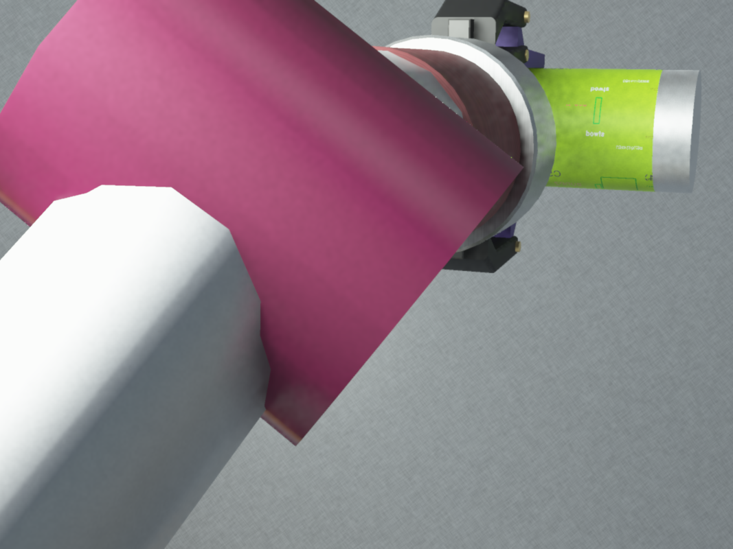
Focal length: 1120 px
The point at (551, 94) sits 19 inches from the camera.
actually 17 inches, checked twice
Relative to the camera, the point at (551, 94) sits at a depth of 17 inches.
